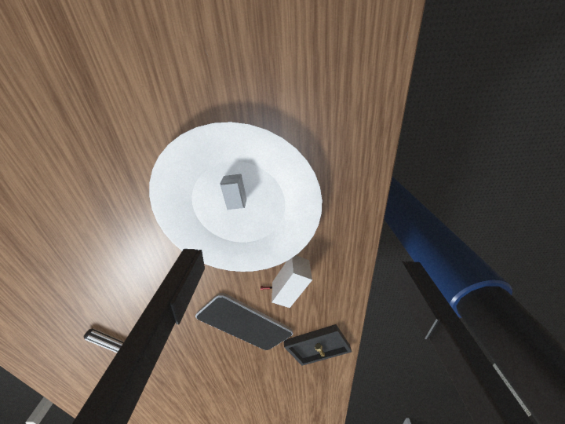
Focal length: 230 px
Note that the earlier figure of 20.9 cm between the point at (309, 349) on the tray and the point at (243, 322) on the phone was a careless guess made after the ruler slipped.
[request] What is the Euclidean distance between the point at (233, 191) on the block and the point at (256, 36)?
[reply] roughly 13.8 cm
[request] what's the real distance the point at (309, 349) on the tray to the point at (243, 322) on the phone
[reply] roughly 15.5 cm
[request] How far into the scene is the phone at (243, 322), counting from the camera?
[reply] roughly 38.9 cm
